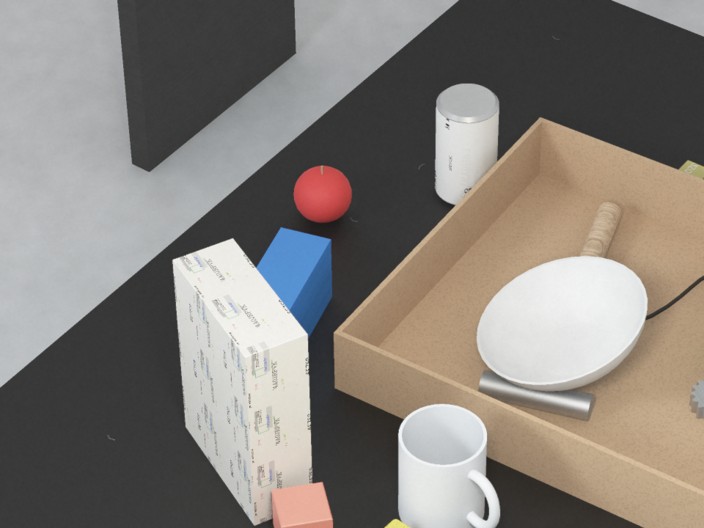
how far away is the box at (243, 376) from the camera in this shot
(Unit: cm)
220 cm
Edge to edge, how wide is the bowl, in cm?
17 cm
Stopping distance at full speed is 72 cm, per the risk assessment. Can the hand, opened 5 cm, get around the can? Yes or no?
no
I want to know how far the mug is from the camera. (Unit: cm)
224 cm
